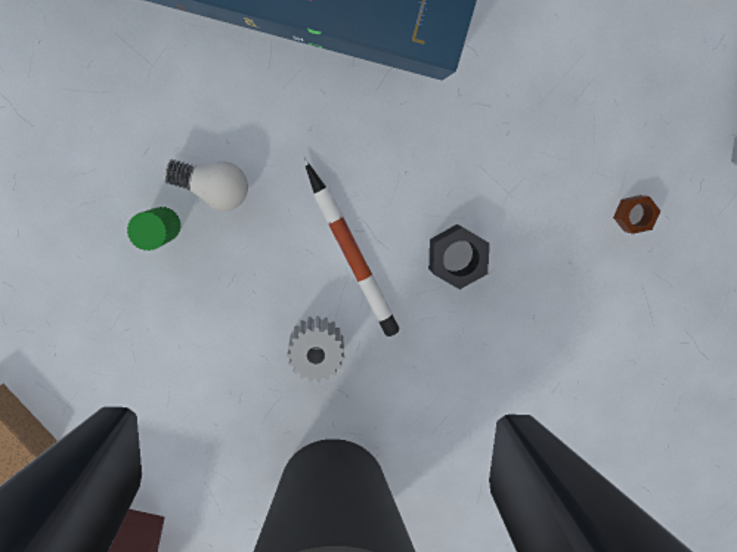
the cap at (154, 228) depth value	10 in
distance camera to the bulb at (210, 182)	10 in
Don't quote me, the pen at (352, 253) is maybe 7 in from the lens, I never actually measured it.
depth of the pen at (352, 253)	11 in
